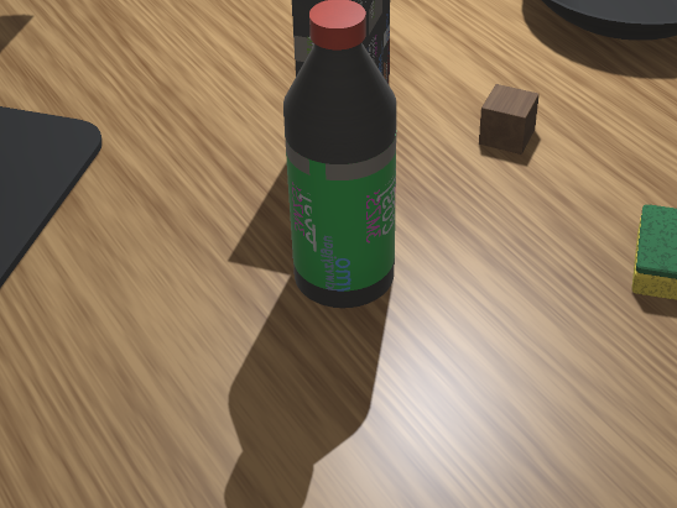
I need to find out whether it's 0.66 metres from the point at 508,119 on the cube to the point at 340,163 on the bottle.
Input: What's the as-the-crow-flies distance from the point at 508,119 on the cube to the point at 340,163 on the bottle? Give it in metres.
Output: 0.213 metres
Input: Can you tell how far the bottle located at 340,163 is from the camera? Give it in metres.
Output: 0.64 metres
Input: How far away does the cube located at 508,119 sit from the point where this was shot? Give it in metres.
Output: 0.812 metres
